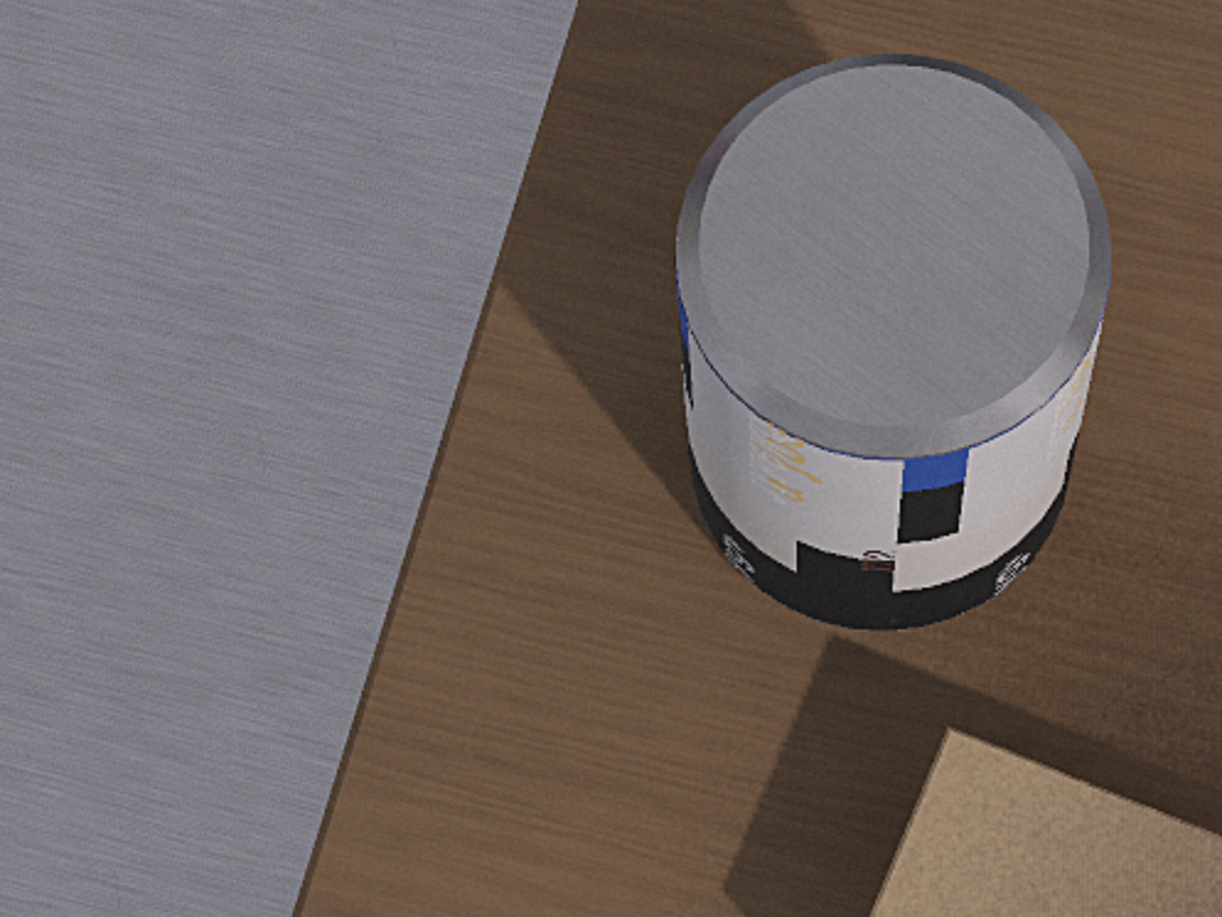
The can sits 655 millimeters from the camera.
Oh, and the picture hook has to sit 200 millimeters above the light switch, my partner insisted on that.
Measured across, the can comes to 70 millimeters.
